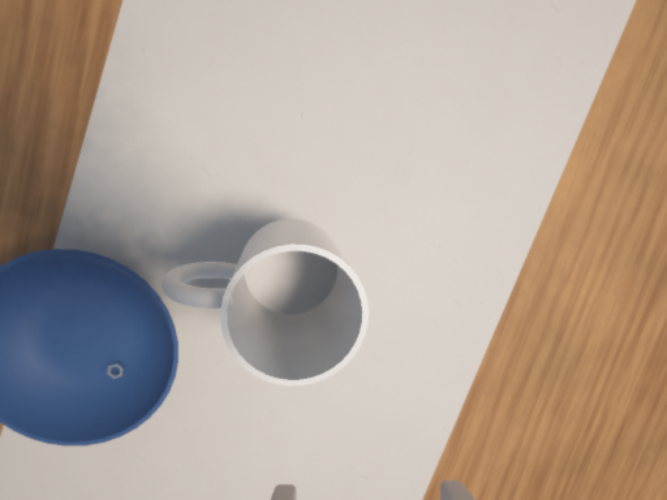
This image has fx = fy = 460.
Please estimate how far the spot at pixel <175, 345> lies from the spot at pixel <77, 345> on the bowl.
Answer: The segment joining the spot at pixel <77, 345> on the bowl and the spot at pixel <175, 345> has a length of 7.7 cm.
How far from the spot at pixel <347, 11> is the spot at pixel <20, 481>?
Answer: From the spot at pixel <20, 481> to the spot at pixel <347, 11> it is 39.4 cm.
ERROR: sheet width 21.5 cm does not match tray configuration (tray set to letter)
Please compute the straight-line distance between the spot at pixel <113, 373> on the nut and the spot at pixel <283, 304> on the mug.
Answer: Straight-line distance, the spot at pixel <113, 373> on the nut to the spot at pixel <283, 304> on the mug: 12.4 cm.
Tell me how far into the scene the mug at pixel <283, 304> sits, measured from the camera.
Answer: The camera sees the mug at pixel <283, 304> at a depth of 31.9 cm.
